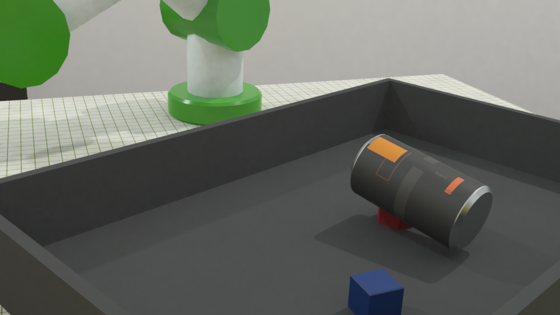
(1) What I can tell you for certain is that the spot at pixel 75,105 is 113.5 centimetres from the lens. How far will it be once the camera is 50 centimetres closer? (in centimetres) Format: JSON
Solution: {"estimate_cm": 63.5}
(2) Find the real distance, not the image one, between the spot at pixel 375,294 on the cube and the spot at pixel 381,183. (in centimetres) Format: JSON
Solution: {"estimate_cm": 16.2}
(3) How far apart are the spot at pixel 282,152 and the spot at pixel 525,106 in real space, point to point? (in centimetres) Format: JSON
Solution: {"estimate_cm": 374.1}
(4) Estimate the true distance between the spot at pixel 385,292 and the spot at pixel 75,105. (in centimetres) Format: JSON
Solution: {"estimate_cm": 75.4}
